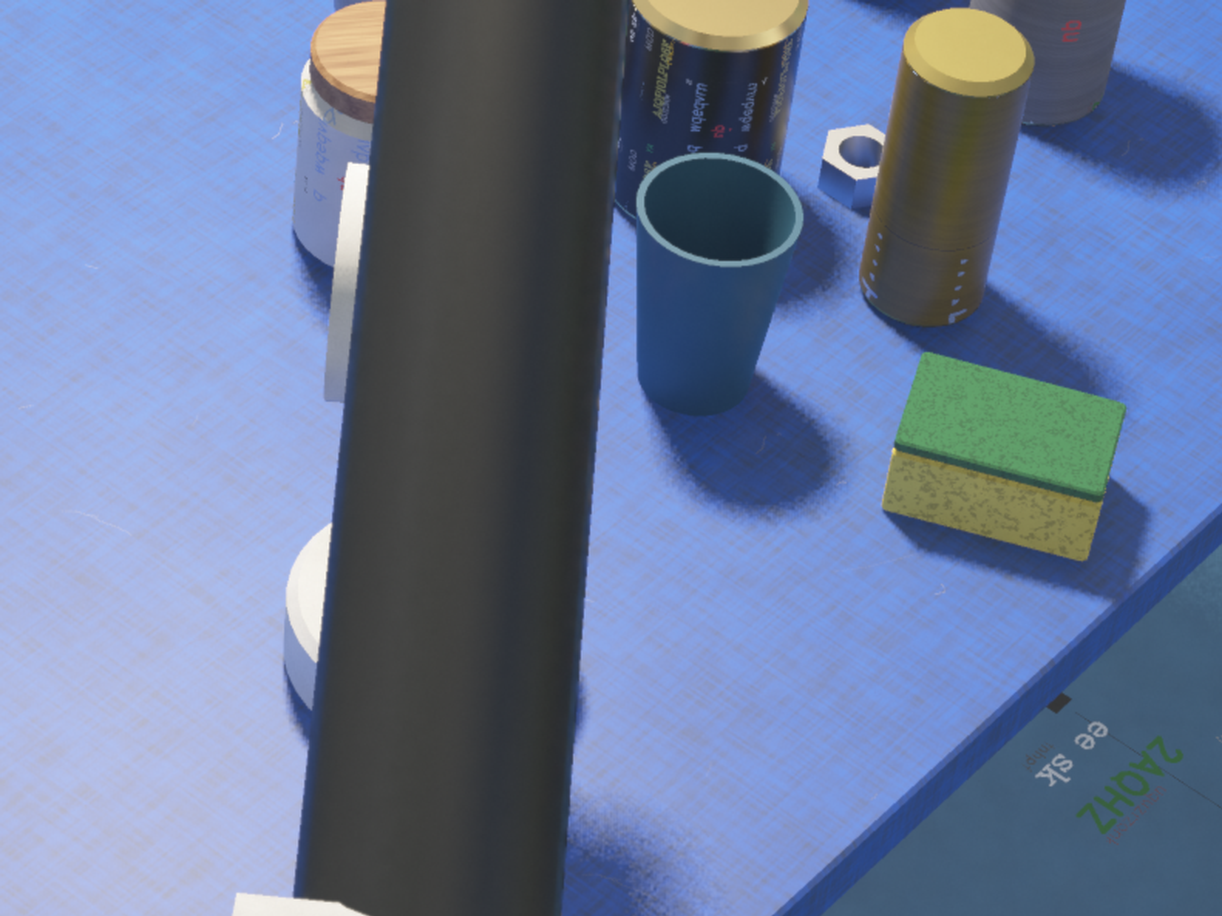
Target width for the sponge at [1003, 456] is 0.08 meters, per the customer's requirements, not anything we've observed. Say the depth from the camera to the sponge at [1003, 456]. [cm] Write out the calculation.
True size ≈ 8.5 cm
Opposite edges: (897, 428), (1106, 483)
Size in pixels = √((1106 - 897)² + (483 - 428)²) = 216 px
Focal length ≈ 4540 px
Distance from the camera = focal length · true size / size in pixels = 4540 · 8.5 / 216 = 178.7 cm
